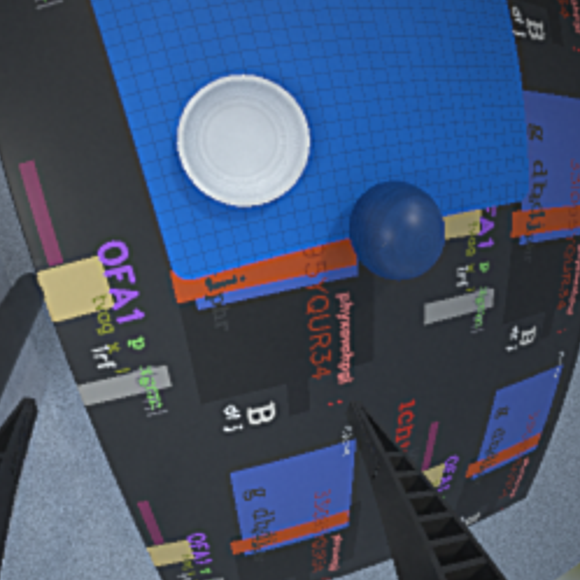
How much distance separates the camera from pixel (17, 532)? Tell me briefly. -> 1168mm or so.
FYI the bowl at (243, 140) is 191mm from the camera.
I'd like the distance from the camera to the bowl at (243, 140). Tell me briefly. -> It's 191mm away.
